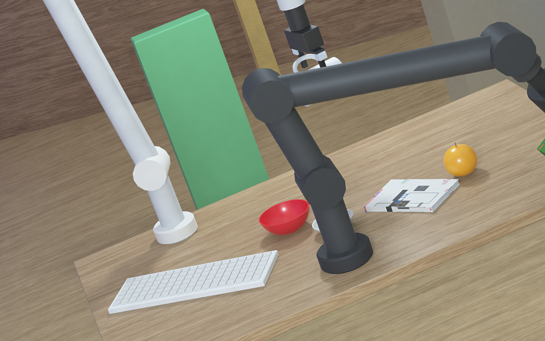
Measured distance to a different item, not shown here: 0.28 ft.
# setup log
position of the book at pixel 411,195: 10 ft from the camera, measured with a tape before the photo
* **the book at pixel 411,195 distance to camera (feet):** 10
